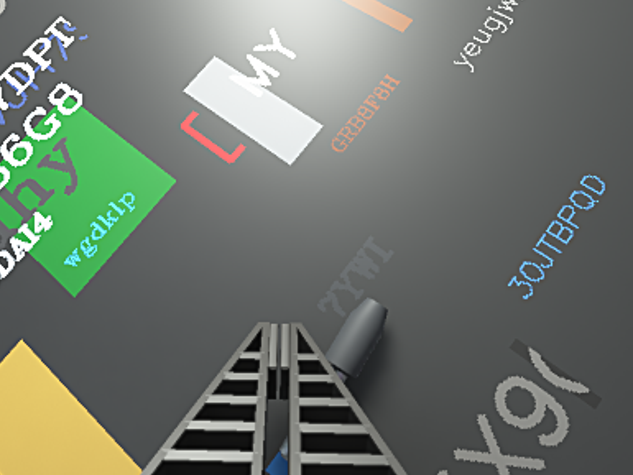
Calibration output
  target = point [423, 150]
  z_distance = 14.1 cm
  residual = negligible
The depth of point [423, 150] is 14.1 cm.
